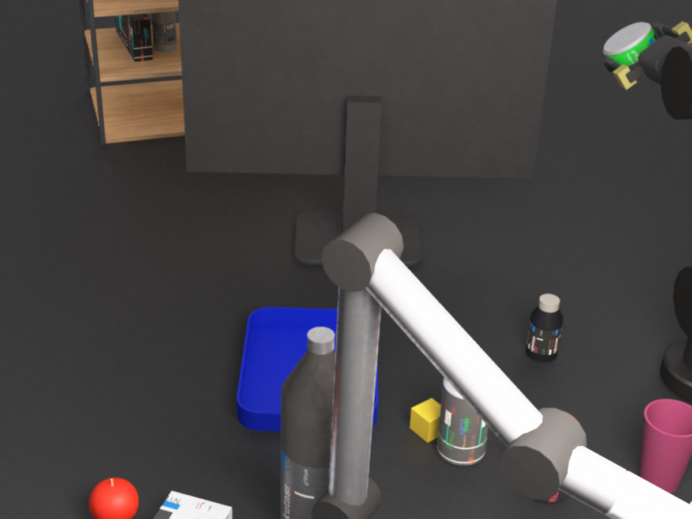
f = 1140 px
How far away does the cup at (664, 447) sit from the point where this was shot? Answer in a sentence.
The camera is separated from the cup at (664, 447) by 1.5 meters.

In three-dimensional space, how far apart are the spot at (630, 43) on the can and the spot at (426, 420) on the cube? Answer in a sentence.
The segment joining the spot at (630, 43) on the can and the spot at (426, 420) on the cube has a length of 0.7 meters.

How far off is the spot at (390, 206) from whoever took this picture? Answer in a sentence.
Along the camera's viewing axis, the spot at (390, 206) is 2.1 meters out.

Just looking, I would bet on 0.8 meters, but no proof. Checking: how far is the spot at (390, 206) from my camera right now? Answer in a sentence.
The camera is separated from the spot at (390, 206) by 2.1 meters.

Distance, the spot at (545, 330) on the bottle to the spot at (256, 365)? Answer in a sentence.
The distance from the spot at (545, 330) on the bottle to the spot at (256, 365) is 0.4 meters.

